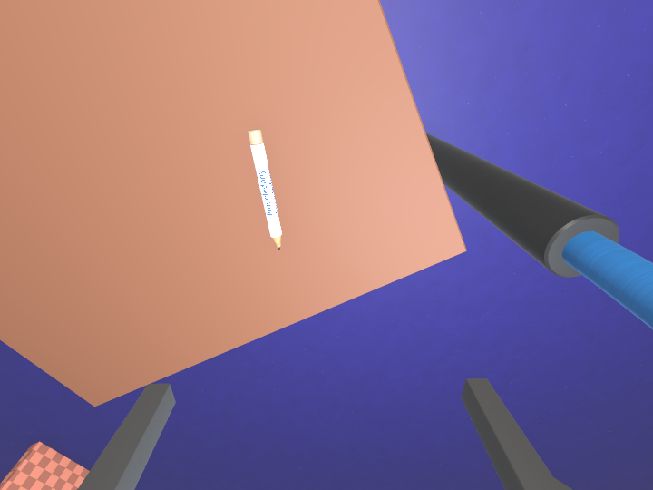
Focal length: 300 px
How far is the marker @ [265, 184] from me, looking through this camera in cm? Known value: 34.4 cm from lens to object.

The depth is 34.4 cm.

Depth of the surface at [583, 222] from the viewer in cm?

36.5 cm.

